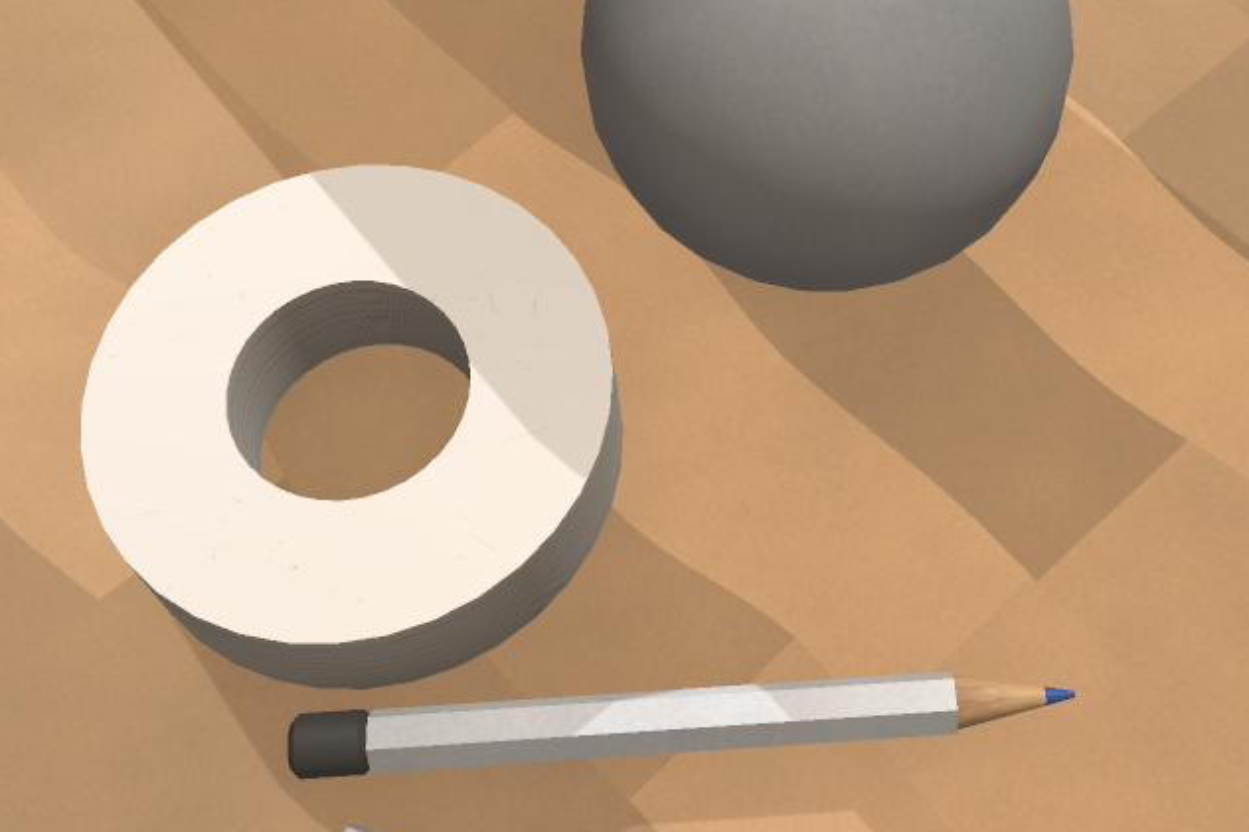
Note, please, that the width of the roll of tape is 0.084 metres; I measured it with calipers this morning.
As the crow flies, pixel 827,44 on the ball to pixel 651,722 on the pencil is 0.107 metres.
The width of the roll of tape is 0.084 metres.
